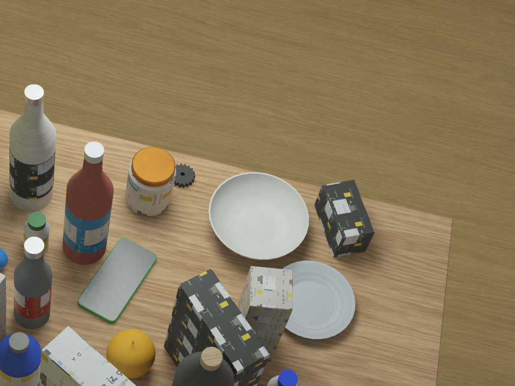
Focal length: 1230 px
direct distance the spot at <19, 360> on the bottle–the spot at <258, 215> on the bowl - 1.8 ft.
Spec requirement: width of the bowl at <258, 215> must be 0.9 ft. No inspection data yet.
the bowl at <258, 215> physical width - 0.6 ft.
